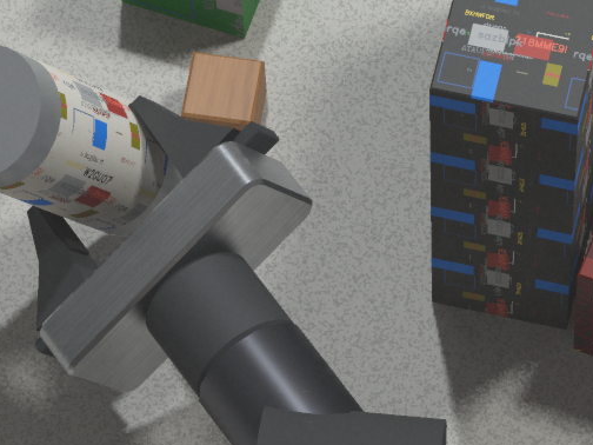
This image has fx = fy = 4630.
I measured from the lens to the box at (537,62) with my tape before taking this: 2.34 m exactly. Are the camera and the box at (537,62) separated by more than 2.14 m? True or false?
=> True.
